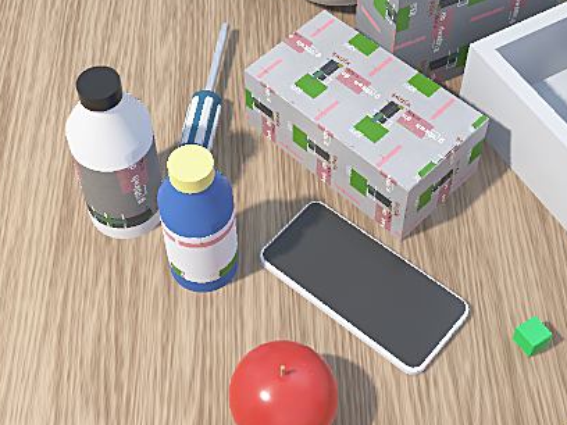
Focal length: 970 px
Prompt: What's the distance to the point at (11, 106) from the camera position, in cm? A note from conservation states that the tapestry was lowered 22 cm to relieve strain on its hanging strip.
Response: About 81.8 cm

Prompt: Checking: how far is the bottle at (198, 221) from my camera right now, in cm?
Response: About 64.3 cm

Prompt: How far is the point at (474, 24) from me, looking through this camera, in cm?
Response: About 78.2 cm

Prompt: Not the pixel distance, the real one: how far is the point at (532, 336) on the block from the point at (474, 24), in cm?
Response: About 25.7 cm

